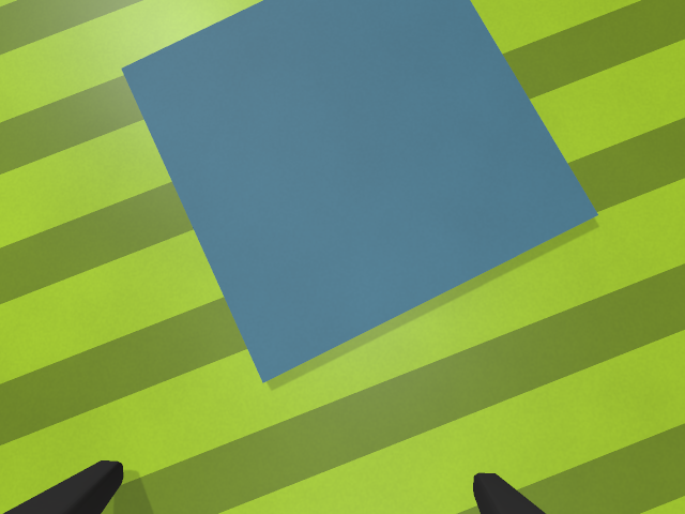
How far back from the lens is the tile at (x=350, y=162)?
4.1 in.
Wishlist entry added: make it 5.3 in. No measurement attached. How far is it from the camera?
4.1 in.
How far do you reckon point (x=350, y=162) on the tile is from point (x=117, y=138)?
2.3 in.
